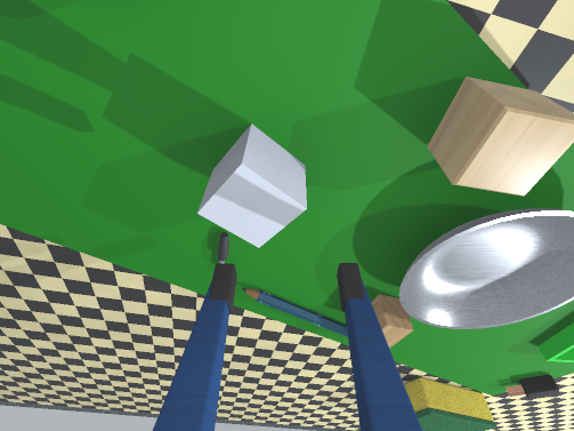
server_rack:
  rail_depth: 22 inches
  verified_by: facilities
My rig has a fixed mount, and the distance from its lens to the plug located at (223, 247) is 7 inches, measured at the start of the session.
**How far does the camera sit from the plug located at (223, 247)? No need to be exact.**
7 inches.

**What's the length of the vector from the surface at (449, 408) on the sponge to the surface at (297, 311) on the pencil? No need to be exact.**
9 inches

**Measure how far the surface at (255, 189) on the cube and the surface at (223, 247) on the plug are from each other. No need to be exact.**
Straight line: 3 inches.

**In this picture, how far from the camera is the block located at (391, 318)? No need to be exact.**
8 inches.

